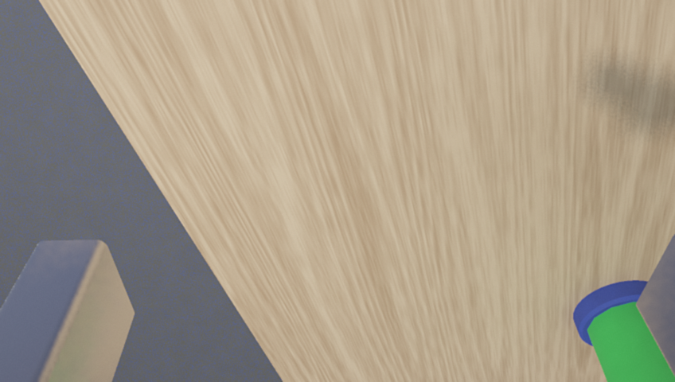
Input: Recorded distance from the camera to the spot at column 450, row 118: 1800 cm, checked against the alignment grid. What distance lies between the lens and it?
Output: I think there's been a mix-up: it looks like 39.3 cm, not 1800 cm.
